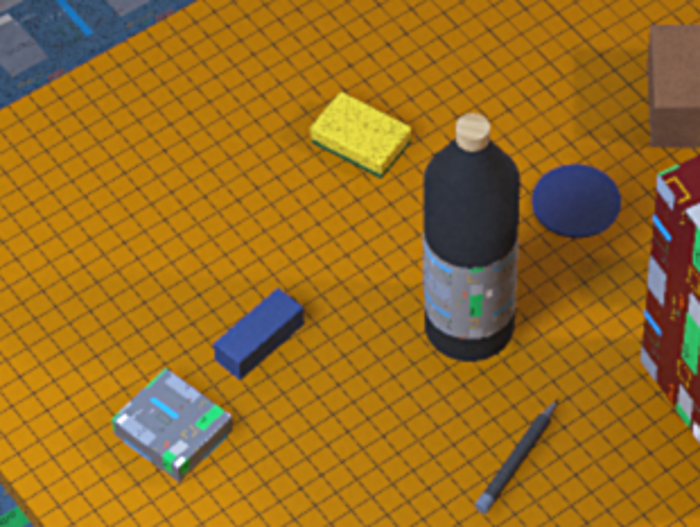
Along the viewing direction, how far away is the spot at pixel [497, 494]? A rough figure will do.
around 296 cm

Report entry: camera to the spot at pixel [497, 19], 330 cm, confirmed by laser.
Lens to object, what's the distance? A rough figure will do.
330 cm

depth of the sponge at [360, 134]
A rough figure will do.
around 318 cm

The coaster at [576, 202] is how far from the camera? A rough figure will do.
around 316 cm

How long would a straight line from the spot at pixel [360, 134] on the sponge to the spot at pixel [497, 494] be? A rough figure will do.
around 43 cm

